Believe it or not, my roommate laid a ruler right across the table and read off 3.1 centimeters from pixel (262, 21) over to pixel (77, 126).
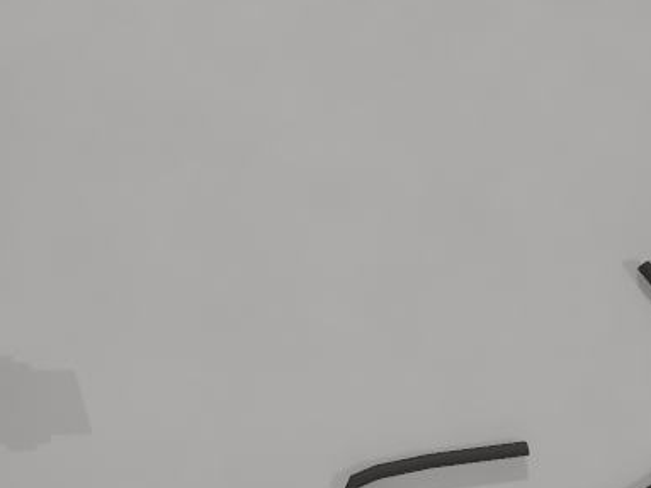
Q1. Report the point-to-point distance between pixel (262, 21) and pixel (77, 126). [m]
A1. 0.031 meters

